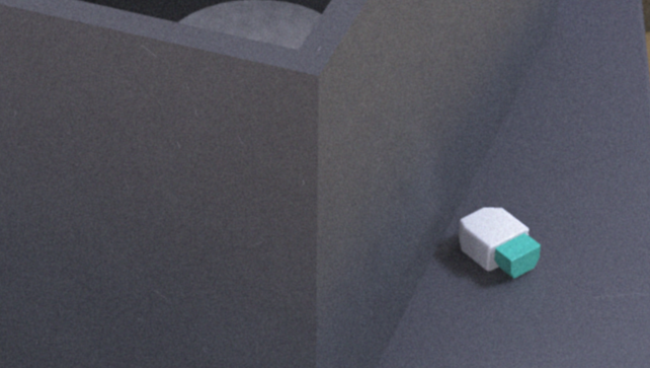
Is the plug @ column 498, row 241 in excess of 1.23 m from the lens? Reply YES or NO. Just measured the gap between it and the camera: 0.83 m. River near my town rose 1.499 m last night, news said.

NO

